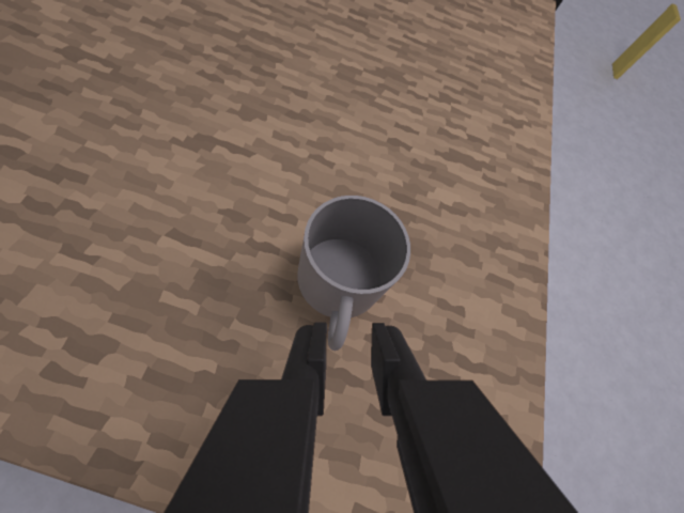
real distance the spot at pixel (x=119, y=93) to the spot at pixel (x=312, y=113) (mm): 218
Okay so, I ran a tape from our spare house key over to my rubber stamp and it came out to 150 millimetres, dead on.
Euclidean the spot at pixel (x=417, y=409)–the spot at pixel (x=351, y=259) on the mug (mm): 248
